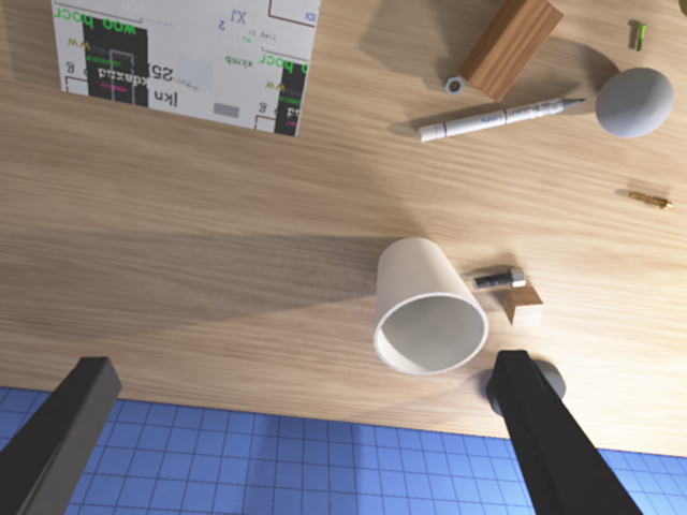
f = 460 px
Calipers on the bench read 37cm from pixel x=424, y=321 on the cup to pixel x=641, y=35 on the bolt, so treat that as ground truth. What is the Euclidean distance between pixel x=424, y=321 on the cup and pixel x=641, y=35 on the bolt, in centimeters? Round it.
37

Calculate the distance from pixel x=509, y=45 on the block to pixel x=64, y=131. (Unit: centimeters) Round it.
44

